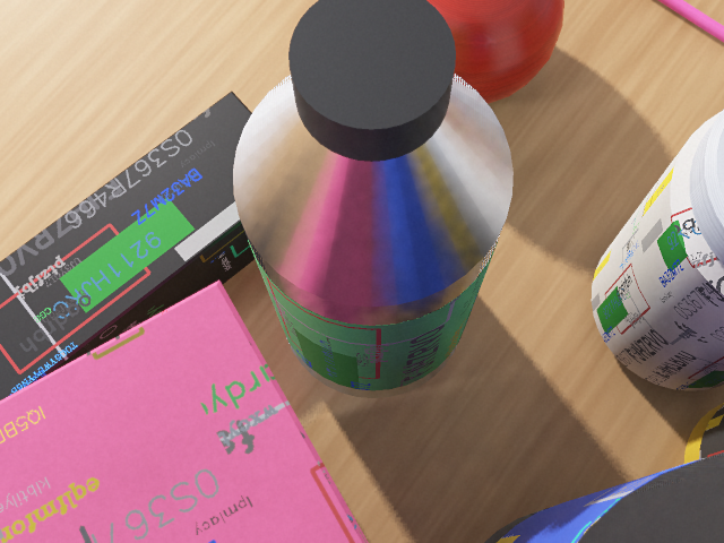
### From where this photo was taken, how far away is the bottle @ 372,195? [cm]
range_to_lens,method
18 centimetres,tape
18 centimetres

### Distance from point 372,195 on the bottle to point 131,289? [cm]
13 centimetres

